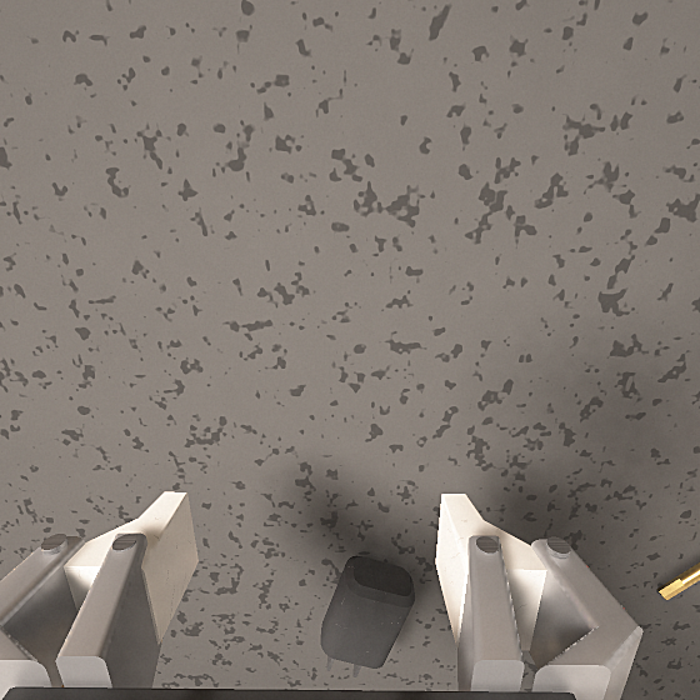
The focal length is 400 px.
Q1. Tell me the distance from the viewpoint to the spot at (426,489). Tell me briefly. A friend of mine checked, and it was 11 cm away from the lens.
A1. It's 11 cm away.

